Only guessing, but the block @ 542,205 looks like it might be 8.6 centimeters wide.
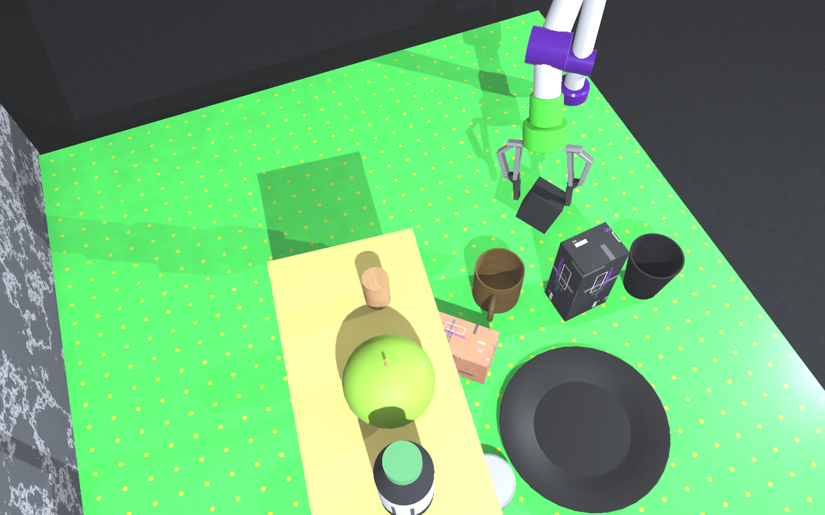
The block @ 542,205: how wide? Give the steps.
Depth ≈ 108.2 cm
Opposite edges: (526, 195), (558, 215)
Apparent size = √((558 − 526)² + (215 − 195)²) = 38 px
Focal length ≈ 660 px
Physical size = depth × apparent size ÷ focal length = 108.2 × 38 ÷ 660 = 6.2 cm
